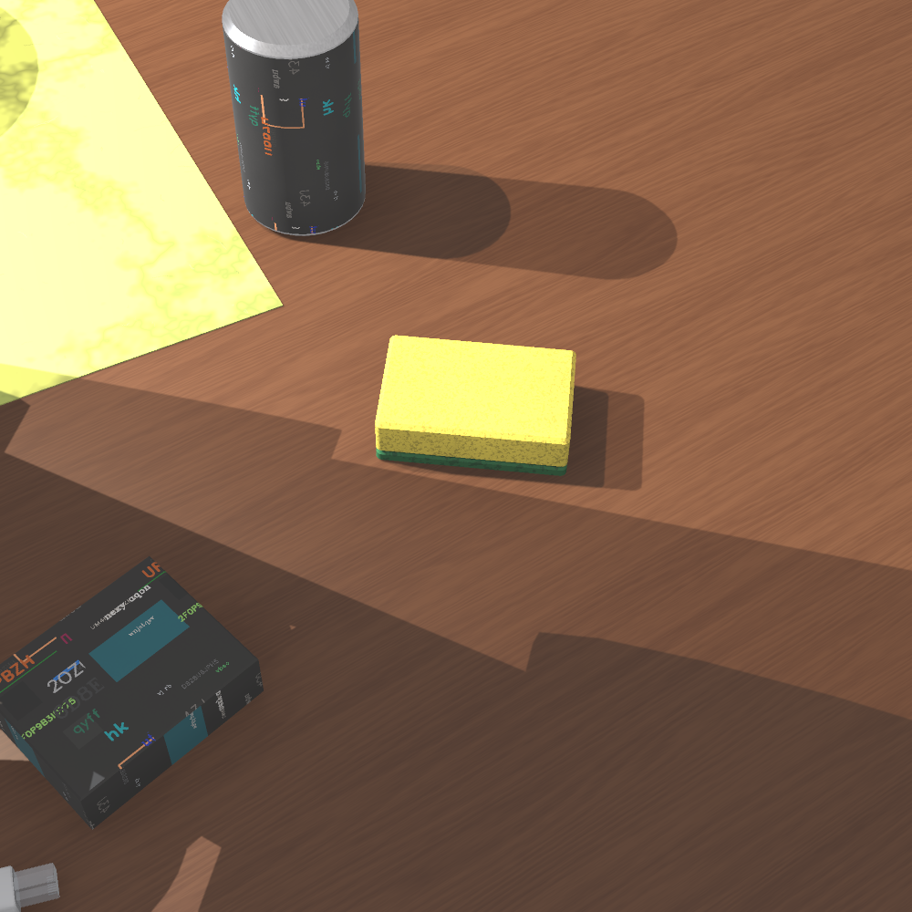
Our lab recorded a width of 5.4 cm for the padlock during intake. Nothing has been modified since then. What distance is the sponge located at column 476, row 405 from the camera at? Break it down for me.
True size ~ 8.9 cm
Opposite edges: (379, 396), (571, 413)
Size in pixels = sqrt((571 - 379)**2 + (413 - 396)**2) = 193 px
Focal length ~ 1490 px
Depth = focal length * true size / size in pixels = 1490 * 8.9 / 193 = 68.7 cm
